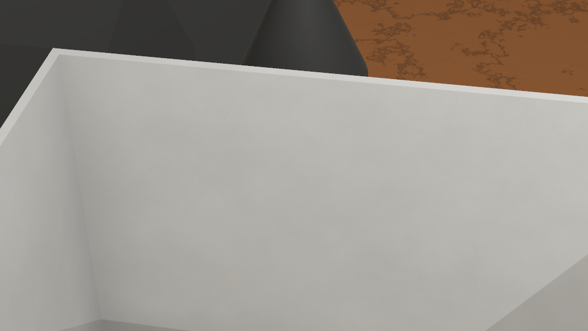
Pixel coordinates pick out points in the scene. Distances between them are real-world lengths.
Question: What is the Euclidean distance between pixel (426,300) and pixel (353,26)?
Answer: 1.981 meters

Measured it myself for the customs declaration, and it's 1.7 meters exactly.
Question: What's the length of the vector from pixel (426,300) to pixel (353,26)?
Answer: 1.7 meters

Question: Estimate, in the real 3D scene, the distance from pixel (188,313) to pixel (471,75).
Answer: 1.552 meters

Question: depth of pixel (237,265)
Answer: 0.638 meters

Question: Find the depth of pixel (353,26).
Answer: 2.295 meters

